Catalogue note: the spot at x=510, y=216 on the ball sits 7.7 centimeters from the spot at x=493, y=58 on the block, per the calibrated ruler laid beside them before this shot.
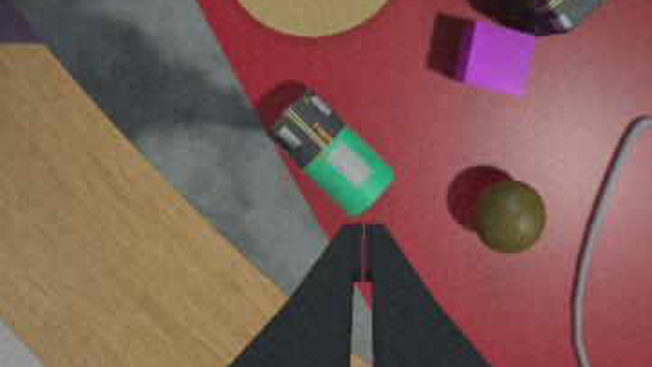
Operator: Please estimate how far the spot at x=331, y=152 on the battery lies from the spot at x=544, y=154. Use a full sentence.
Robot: A string stretched from the spot at x=331, y=152 on the battery to the spot at x=544, y=154 would measure 12.3 centimeters.
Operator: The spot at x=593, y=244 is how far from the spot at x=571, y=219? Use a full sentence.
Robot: A string stretched from the spot at x=571, y=219 to the spot at x=593, y=244 would measure 2.5 centimeters.
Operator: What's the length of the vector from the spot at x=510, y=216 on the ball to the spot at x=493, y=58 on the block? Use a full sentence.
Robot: The 3D distance between the spot at x=510, y=216 on the ball and the spot at x=493, y=58 on the block comes to 7.7 centimeters.
